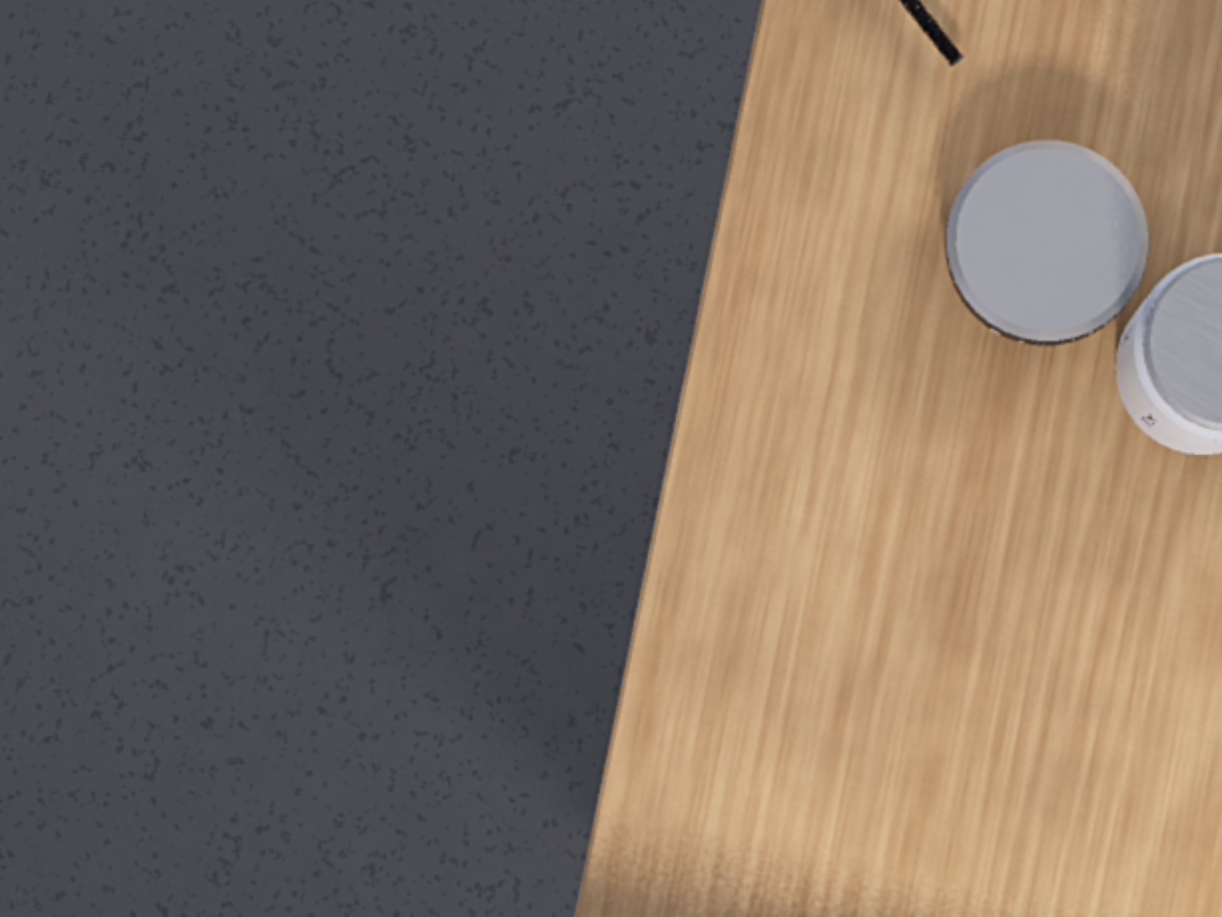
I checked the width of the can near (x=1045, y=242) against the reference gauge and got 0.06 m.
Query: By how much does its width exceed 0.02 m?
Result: 0.04 m
